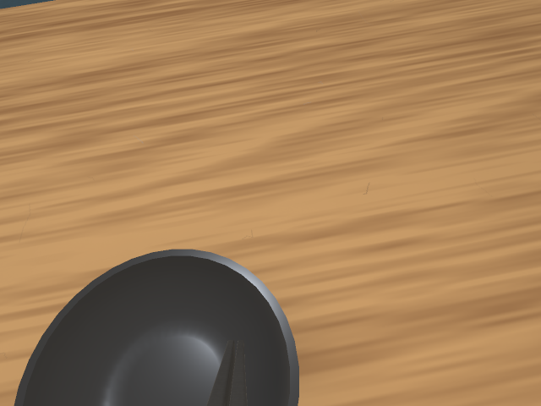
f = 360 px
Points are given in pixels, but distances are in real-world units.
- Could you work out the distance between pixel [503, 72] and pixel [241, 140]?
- 0.17 m
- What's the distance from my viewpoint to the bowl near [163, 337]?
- 0.143 m
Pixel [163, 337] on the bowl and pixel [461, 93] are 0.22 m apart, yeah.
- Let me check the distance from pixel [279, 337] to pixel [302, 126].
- 0.132 m
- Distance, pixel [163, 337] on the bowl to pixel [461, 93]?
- 0.22 m
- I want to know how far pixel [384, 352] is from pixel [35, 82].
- 0.292 m
